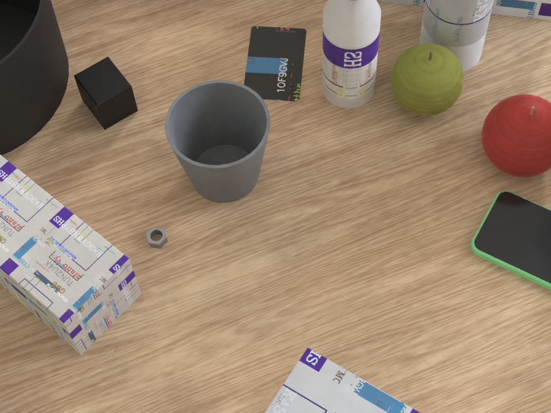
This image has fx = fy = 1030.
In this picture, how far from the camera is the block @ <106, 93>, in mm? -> 925
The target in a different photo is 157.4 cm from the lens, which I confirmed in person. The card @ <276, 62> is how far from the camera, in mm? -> 985
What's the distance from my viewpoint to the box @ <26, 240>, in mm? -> 822
